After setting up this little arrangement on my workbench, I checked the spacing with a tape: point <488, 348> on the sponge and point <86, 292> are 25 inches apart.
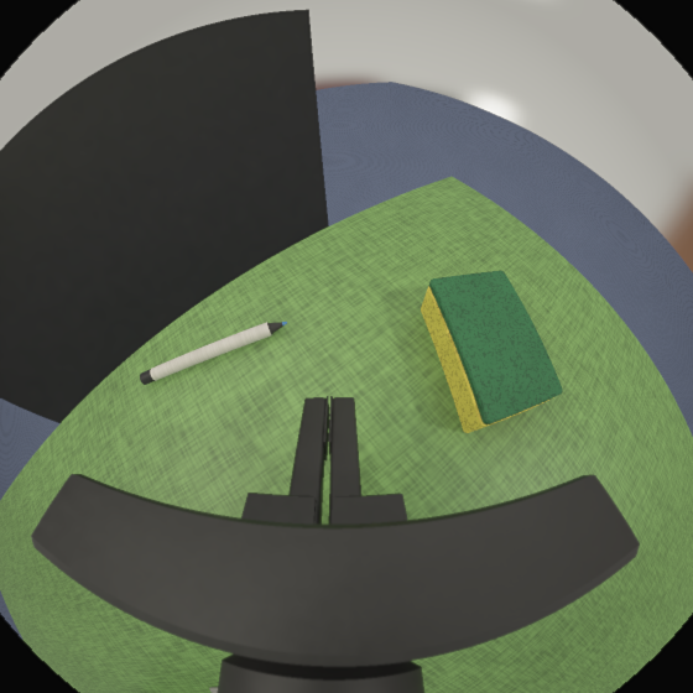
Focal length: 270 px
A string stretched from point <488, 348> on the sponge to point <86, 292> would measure 25 inches.
